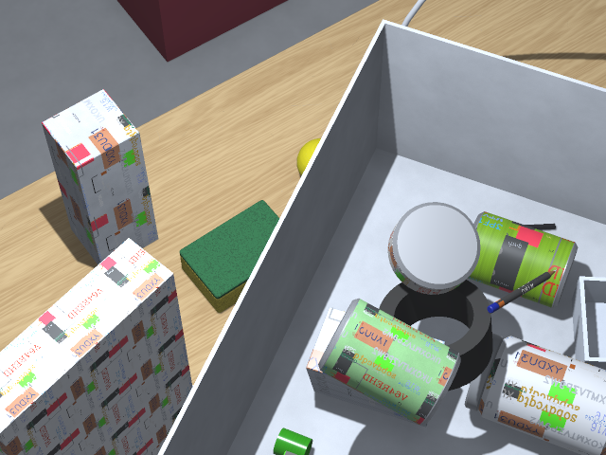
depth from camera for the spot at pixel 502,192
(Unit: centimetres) approx. 151.5 cm
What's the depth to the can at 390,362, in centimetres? approx. 115.6 cm
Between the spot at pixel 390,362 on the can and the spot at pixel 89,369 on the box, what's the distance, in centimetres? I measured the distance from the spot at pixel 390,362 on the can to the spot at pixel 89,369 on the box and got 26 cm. 26 cm
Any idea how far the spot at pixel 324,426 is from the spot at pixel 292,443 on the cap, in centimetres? approx. 5.2 cm
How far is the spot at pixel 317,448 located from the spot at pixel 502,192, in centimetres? approx. 37.5 cm
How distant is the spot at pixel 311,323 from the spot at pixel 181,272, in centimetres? approx. 15.7 cm
